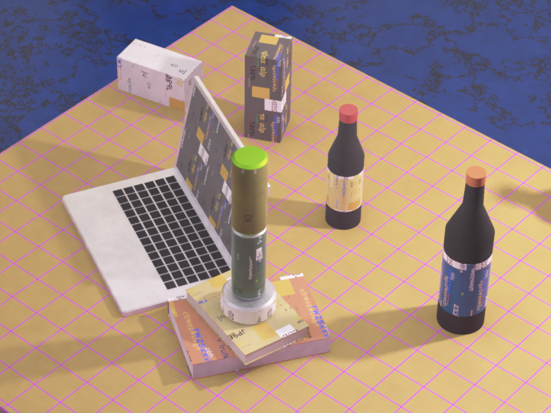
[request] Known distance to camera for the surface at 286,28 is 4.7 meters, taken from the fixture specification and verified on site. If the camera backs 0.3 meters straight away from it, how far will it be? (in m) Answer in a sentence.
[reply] That comes to 5 meters.
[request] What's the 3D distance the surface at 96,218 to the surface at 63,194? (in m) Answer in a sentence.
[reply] I get 0.1 meters.
